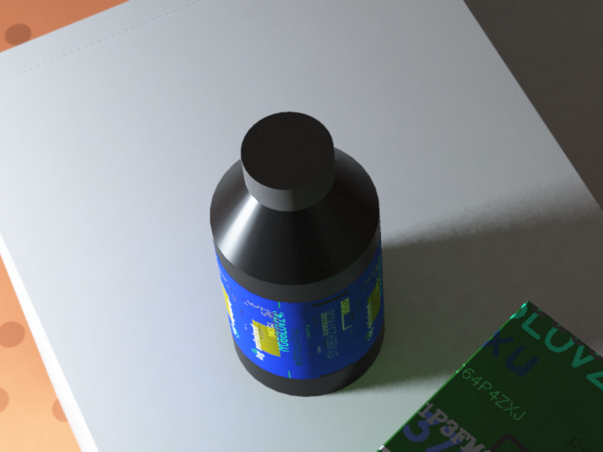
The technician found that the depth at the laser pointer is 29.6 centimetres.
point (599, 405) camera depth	58.7 centimetres
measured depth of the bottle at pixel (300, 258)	60.6 centimetres
